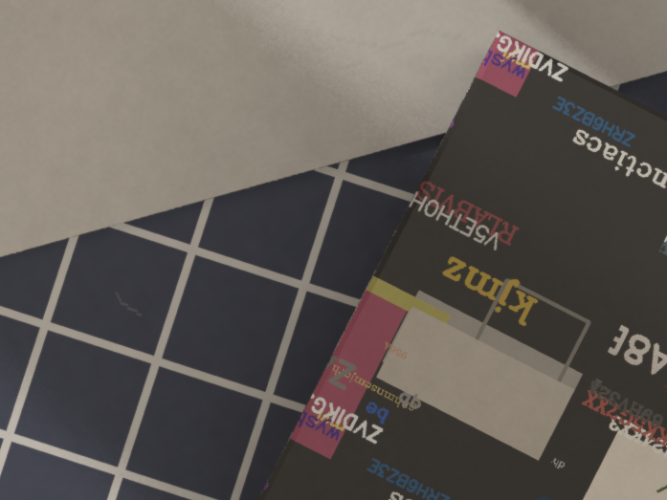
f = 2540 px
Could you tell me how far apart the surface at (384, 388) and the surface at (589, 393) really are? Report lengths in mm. about 29 mm
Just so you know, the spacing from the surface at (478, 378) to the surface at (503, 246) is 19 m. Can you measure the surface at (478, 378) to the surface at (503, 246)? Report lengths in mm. 19 m can't be right. It looks like about 19 mm.
